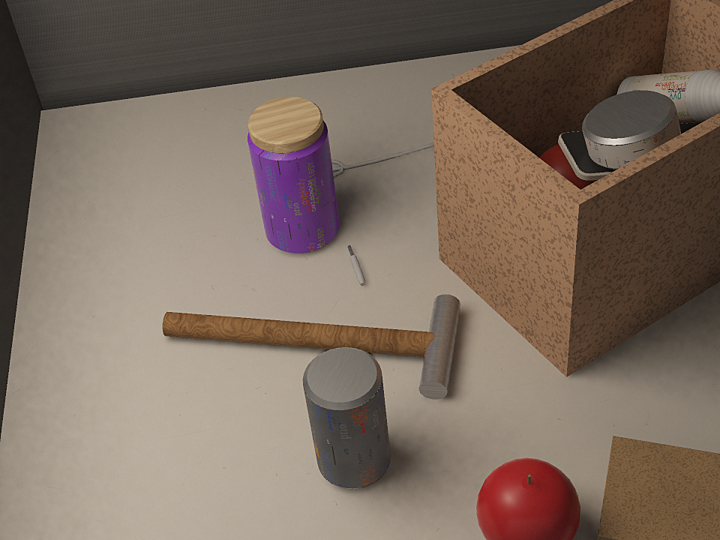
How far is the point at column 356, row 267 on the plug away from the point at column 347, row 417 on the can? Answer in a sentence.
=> Measured point to point, the point at column 356, row 267 on the plug and the point at column 347, row 417 on the can are 28.7 cm apart.
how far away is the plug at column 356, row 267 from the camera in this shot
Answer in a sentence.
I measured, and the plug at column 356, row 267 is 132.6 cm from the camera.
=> Seen from the camera, the plug at column 356, row 267 lies at a depth of 132.6 cm.
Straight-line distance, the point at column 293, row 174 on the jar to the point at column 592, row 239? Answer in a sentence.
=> Measured point to point, the point at column 293, row 174 on the jar and the point at column 592, row 239 are 35.3 cm apart.
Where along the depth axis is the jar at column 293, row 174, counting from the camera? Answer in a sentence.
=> Seen from the camera, the jar at column 293, row 174 lies at a depth of 126.6 cm.
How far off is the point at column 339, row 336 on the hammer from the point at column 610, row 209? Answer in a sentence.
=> The 3D distance between the point at column 339, row 336 on the hammer and the point at column 610, row 209 comes to 32.7 cm.
